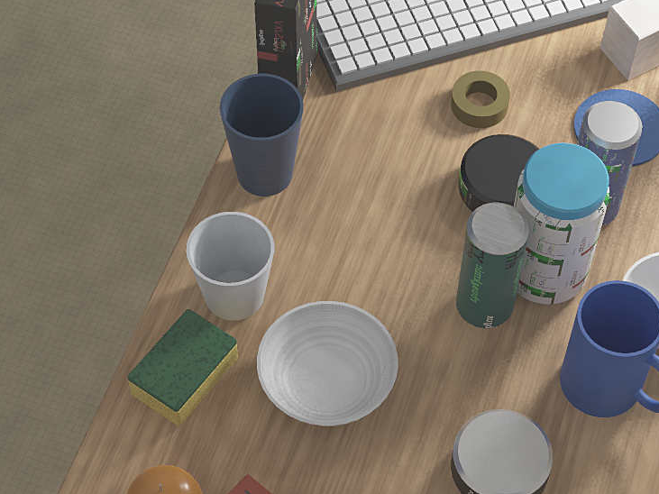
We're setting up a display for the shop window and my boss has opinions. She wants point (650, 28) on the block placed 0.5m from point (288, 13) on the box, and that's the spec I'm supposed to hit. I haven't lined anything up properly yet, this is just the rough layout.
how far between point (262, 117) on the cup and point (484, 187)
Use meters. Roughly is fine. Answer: 0.2
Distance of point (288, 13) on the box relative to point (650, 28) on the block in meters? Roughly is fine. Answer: 0.4
